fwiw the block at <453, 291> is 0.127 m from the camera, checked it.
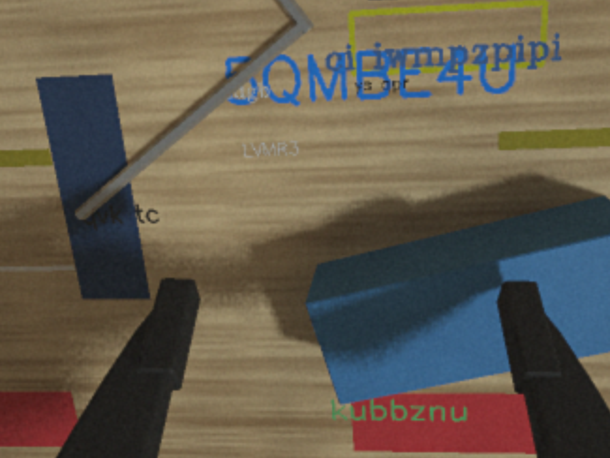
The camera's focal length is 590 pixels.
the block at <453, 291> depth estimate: 0.127 m
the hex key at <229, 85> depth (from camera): 0.139 m
